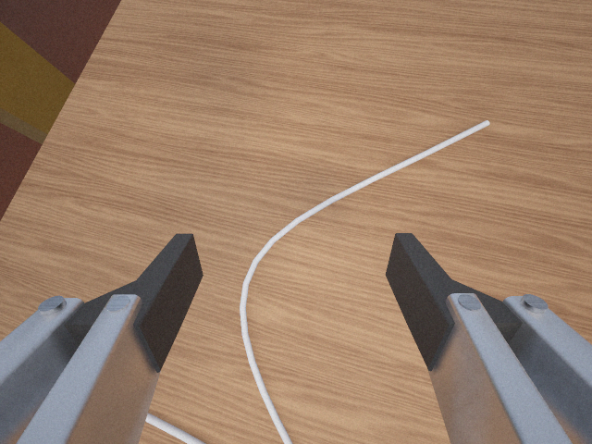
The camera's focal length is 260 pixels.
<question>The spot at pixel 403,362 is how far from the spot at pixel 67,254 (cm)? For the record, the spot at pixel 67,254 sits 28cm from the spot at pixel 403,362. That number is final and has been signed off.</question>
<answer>28cm</answer>
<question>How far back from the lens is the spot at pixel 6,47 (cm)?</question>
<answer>94.3cm</answer>
